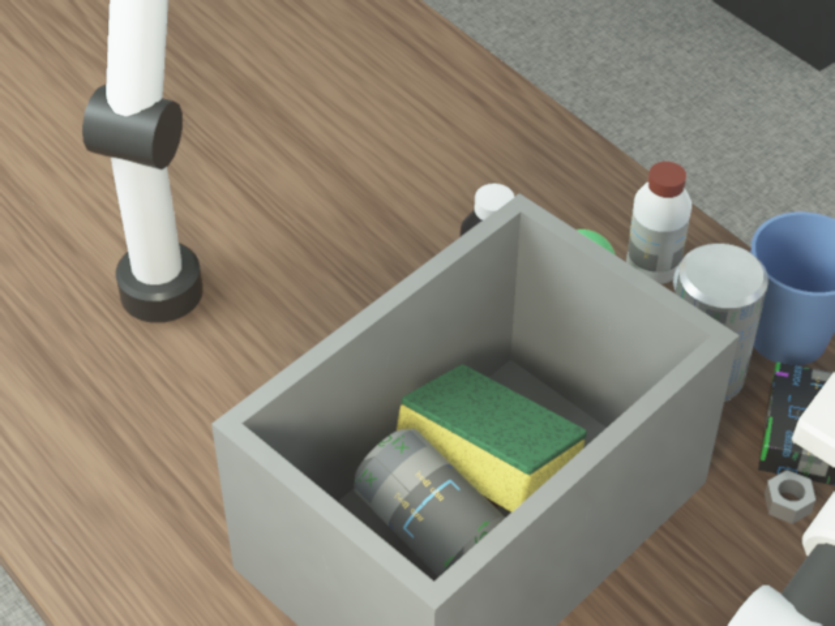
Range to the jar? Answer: Approximately 1076 millimetres.
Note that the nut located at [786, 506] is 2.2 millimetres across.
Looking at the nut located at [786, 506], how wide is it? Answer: That 2.2 millimetres doesn't fit this picture. I'd estimate 37 millimetres.
